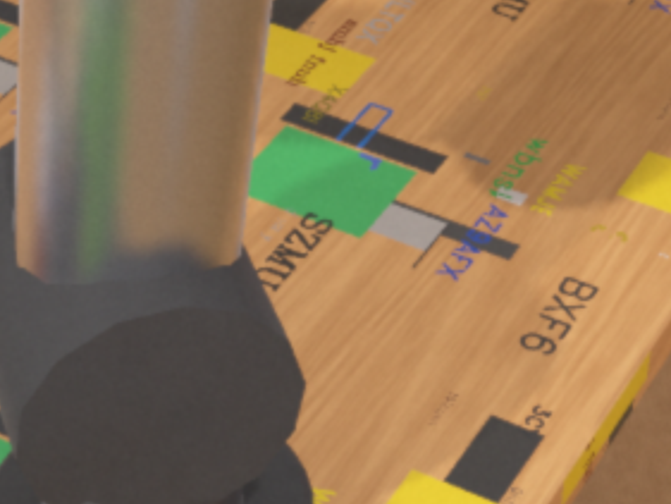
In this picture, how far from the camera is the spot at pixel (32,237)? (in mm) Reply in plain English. The range from the camera to the spot at pixel (32,237) is 656 mm.
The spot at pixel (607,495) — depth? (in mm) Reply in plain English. Seen from the camera, the spot at pixel (607,495) lies at a depth of 1812 mm.
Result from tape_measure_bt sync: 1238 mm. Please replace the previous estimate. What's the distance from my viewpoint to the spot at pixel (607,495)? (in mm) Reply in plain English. The range from the camera to the spot at pixel (607,495) is 1238 mm.
